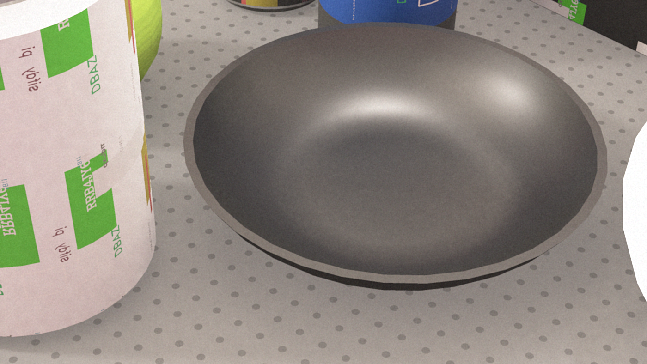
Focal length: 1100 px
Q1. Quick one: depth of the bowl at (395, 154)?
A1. 14.6 inches

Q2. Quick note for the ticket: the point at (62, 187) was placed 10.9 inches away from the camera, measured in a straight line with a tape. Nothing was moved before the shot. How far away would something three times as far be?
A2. 32.7 inches

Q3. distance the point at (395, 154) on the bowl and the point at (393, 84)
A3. 1.3 inches

